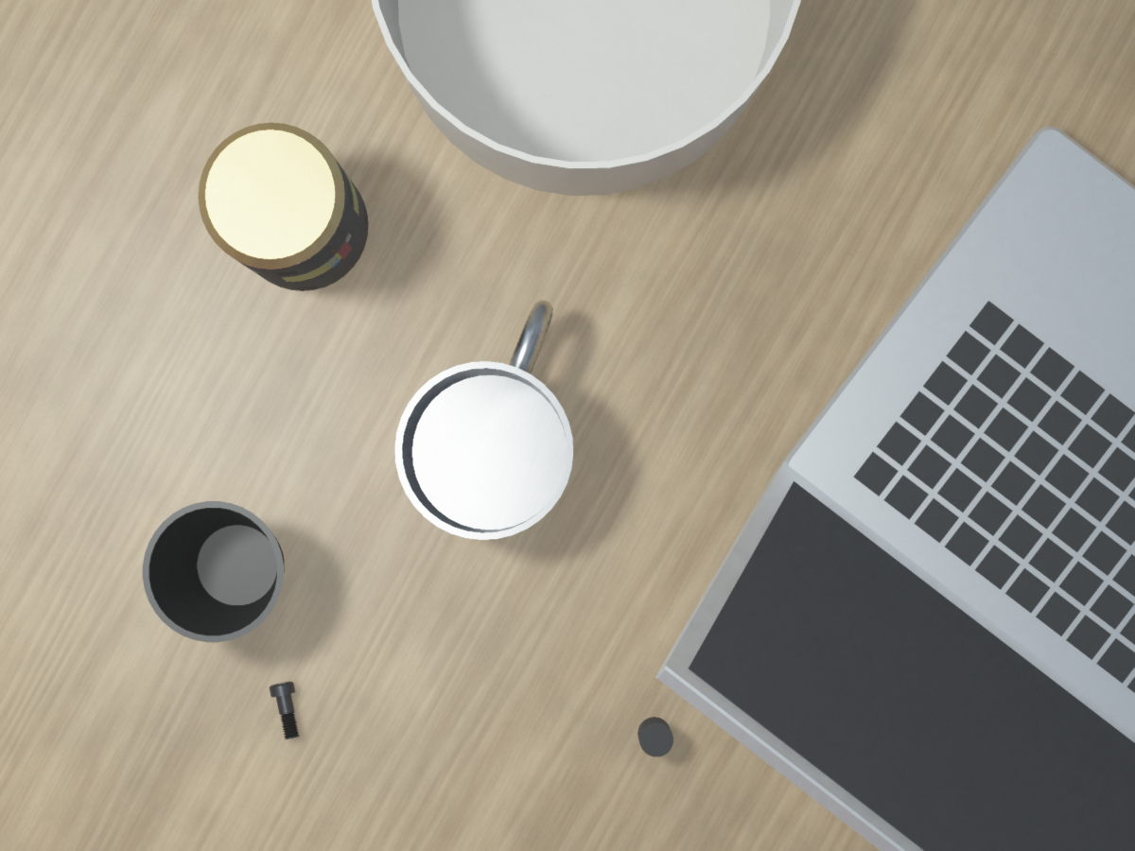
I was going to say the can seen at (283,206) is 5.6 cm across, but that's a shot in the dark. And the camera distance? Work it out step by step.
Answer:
Actual span ≈ 6.4 cm
Endpoints: (233, 258), (334, 157)
Apparent span = sqrt((334 - 233)^2 + (258 - 157)^2) = 143 px
Focal length ≈ 2130 px
Depth = focal length * actual span / apparent span = 2130 * 6.4 / 143 = 95.3 cm
